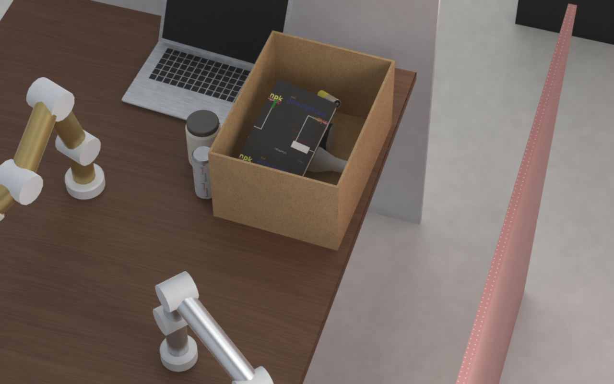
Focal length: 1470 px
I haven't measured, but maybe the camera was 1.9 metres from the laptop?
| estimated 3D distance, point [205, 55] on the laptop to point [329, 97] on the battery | 0.44 metres |
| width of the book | 0.15 metres |
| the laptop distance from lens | 3.66 metres |
